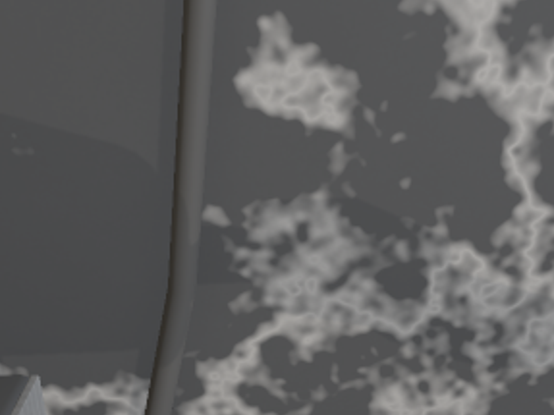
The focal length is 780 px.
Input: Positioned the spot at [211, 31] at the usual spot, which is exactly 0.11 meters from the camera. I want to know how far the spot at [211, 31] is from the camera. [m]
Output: 0.11 meters
